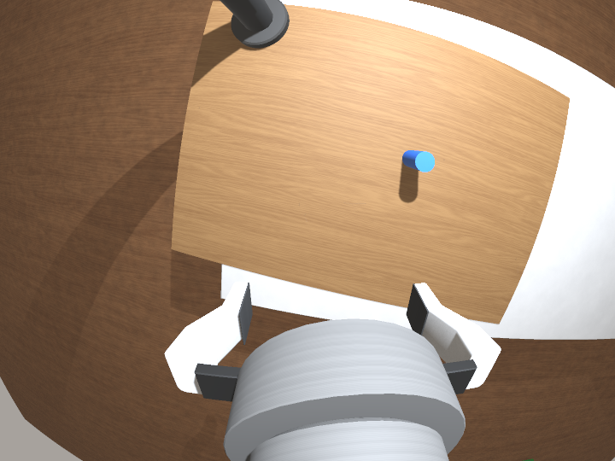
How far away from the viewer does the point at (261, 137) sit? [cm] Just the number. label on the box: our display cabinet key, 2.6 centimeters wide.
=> 44.7
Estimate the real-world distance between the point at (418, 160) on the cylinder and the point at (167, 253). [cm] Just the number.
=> 133.8
